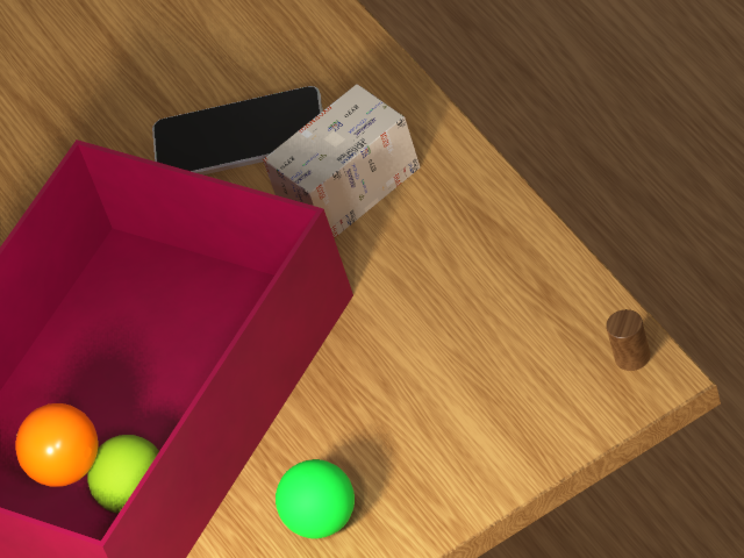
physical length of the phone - 0.5 ft
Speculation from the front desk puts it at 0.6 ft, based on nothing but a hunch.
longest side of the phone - 0.5 ft
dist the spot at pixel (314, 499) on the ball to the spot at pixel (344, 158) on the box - 1.2 ft
